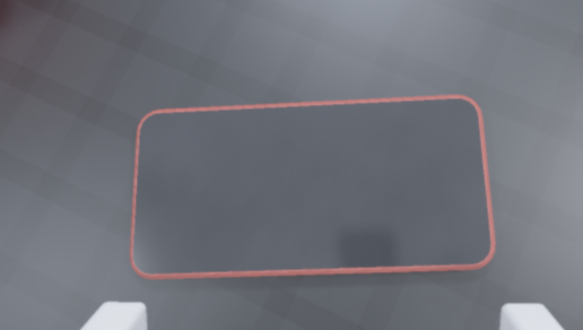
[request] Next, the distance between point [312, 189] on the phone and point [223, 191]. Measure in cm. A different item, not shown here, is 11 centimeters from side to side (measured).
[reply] 3.8 centimetres
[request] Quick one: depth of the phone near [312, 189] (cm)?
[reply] 21.1 centimetres
